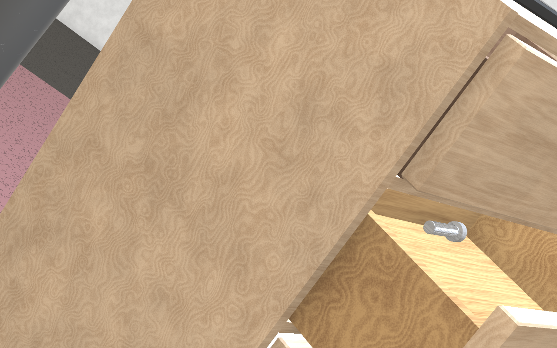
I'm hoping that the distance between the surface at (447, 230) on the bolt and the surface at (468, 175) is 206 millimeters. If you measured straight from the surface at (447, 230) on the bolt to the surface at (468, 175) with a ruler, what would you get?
285 millimeters
